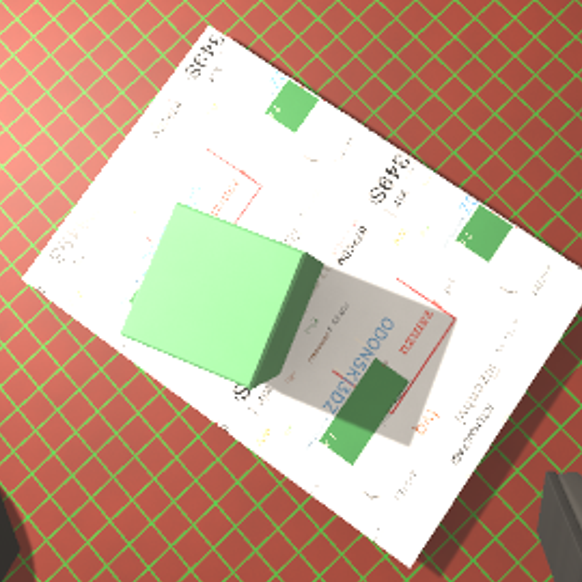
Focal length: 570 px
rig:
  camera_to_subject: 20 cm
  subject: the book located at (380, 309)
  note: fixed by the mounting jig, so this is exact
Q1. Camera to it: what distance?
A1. 20 cm

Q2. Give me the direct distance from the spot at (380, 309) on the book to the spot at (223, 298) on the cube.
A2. About 6 cm

